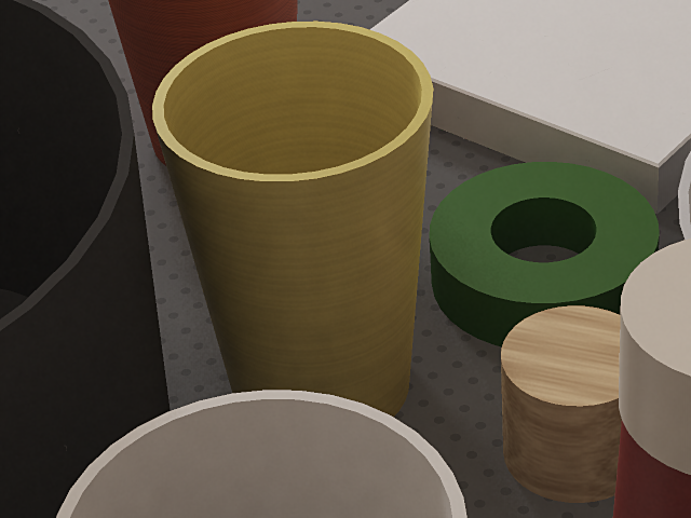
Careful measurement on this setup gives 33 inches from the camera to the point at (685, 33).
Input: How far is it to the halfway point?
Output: 16.5 inches
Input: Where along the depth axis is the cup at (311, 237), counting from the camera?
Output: 24.7 inches
